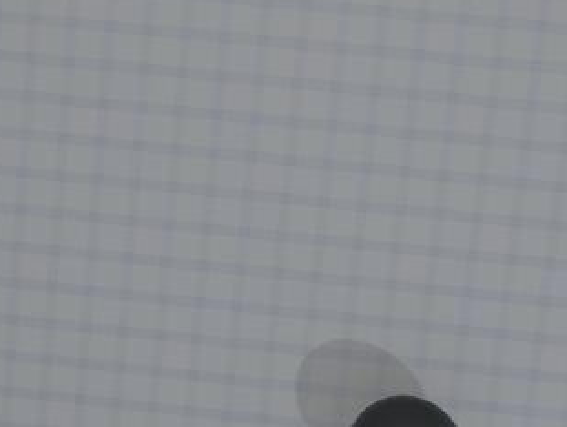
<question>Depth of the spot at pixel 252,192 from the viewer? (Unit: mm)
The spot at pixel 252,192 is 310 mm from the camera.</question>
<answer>310</answer>
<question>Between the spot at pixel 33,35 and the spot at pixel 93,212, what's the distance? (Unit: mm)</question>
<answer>62</answer>
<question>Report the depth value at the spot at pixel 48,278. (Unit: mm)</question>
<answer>313</answer>
